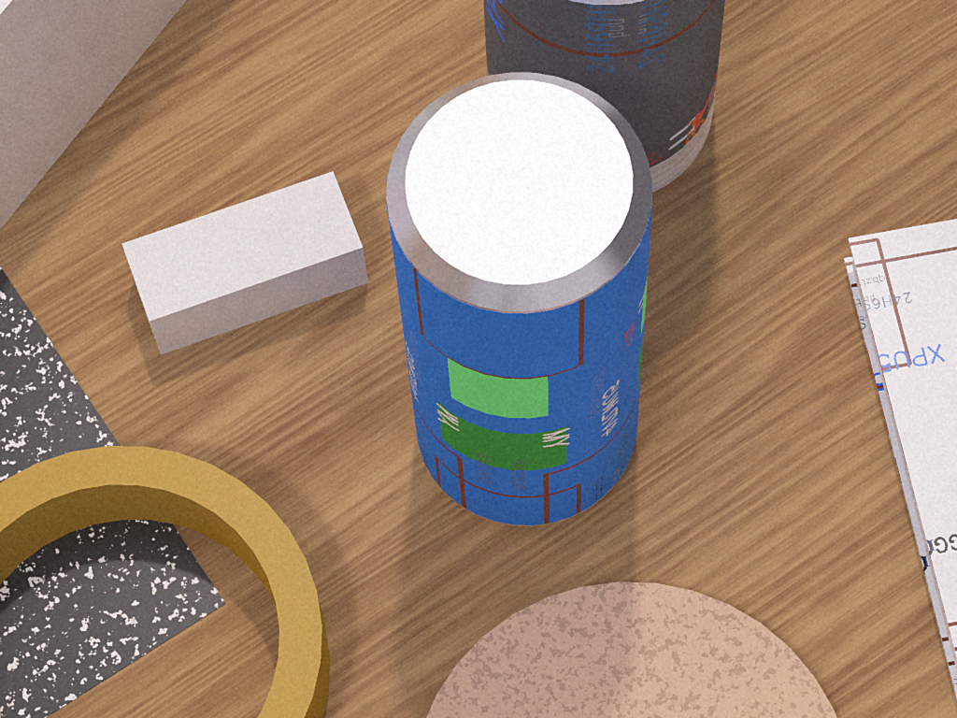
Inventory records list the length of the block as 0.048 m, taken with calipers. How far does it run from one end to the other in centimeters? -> 4.8
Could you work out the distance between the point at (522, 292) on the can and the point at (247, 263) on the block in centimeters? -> 12.8
